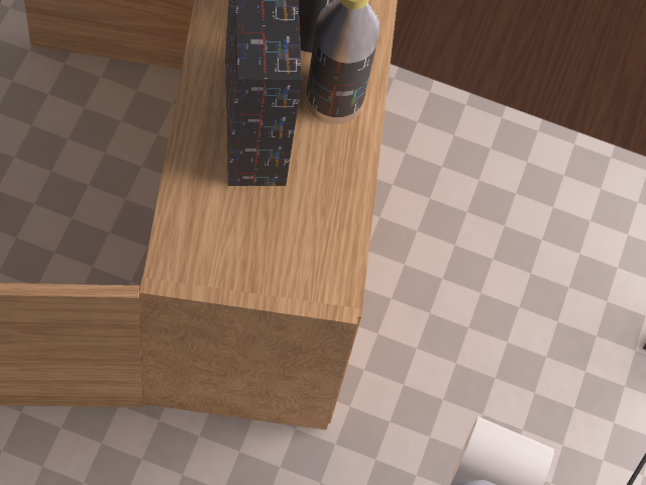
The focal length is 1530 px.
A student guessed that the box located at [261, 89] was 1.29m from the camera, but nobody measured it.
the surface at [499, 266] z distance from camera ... 1.96m.
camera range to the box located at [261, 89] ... 1.44m.
